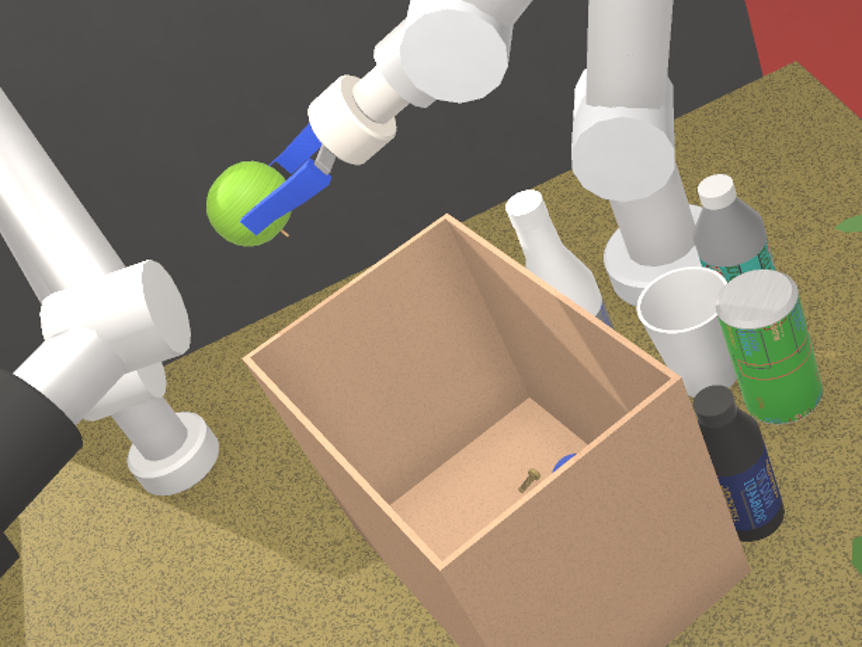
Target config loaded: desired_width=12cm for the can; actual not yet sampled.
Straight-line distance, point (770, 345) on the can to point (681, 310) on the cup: 14cm.
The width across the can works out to 6cm.
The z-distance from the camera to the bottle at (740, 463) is 98cm.
